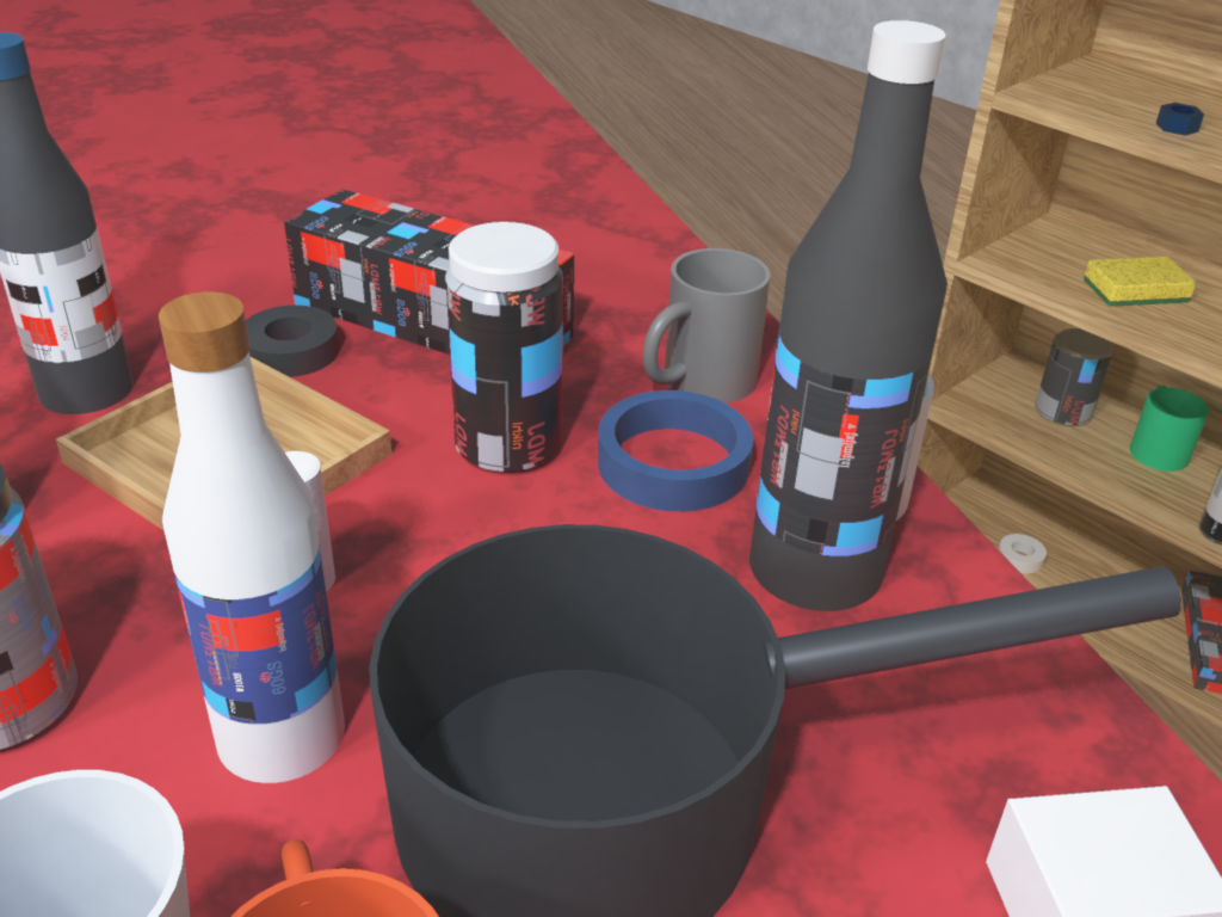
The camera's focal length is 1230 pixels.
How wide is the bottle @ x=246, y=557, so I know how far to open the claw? about 5.8 cm
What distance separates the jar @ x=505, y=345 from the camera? about 69.9 cm
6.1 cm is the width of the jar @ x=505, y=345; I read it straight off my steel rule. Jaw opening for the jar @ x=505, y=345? 6.1 cm
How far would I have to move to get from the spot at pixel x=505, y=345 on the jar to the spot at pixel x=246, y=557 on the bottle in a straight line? about 23.7 cm
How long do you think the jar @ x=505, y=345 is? about 14.1 cm
